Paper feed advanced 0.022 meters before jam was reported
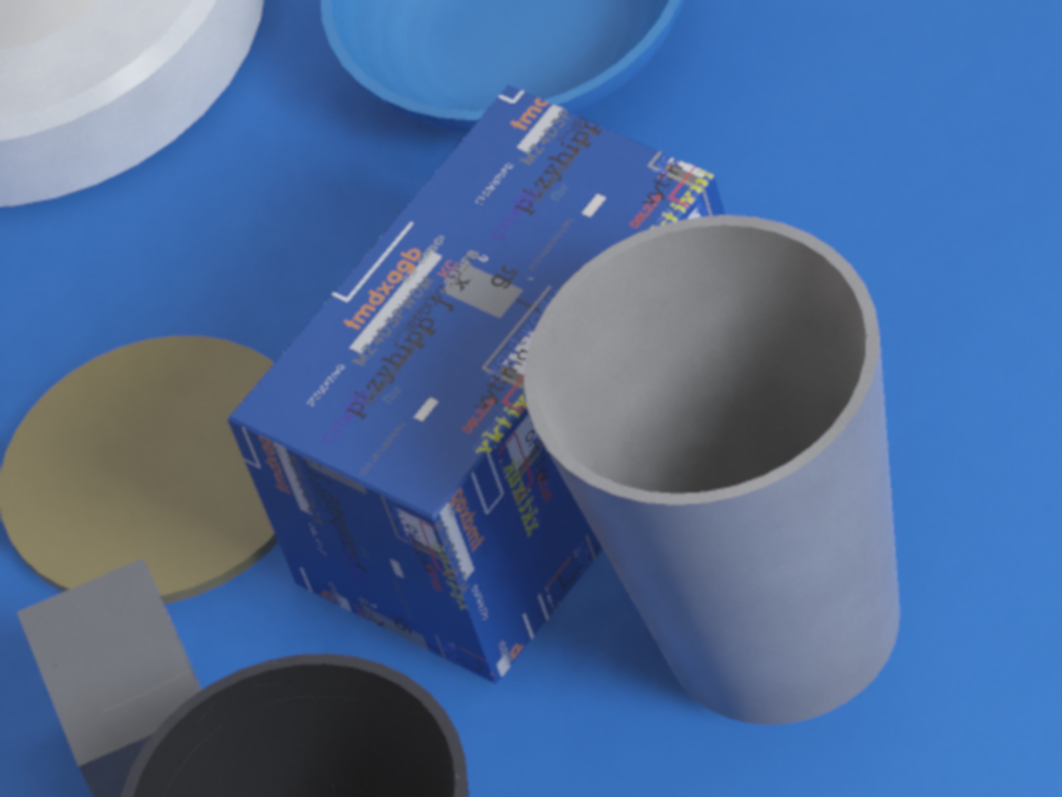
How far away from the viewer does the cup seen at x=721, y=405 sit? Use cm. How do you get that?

True size ≈ 7.9 cm
Endpoints: (567, 484), (887, 459)
Size in the image = √((887 - 567)² + (484 - 459)²) = 321 px
Focal length ≈ 5780 px
Distance from the camera = focal length · true size / size in the image = 5780 · 7.9 / 321 = 142.2 cm
